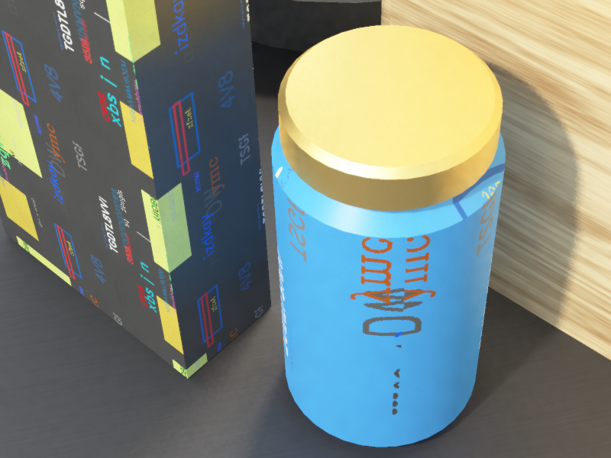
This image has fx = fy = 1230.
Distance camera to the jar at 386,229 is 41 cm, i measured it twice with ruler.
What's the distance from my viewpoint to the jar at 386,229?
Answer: 41 cm from the camera.
